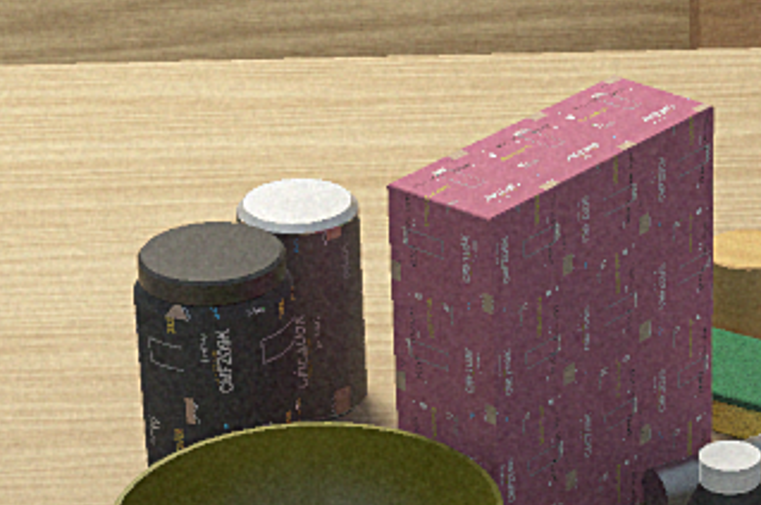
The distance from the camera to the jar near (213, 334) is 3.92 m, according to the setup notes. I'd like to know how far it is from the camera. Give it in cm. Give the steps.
Depth = 392.0 cm, as given
No estimate is needed, so the answer is 392.0 cm.
